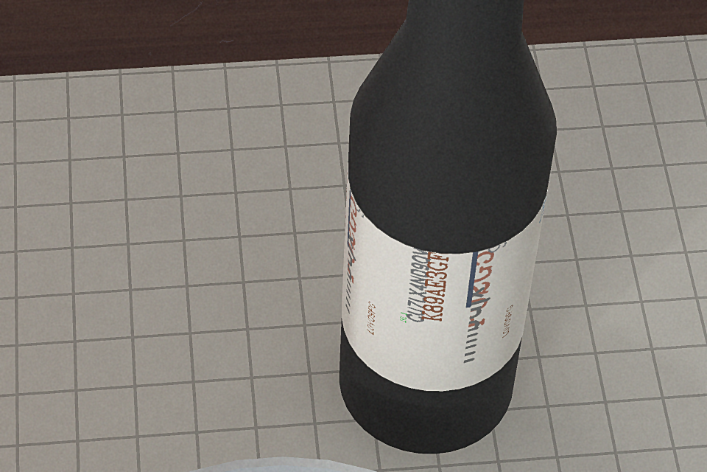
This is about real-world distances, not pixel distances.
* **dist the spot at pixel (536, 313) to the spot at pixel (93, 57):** 19 inches
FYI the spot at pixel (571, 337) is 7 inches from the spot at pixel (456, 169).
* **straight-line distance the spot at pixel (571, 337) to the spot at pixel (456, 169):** 7 inches
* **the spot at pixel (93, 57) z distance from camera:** 49 inches
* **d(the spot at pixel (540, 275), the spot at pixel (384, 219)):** 6 inches
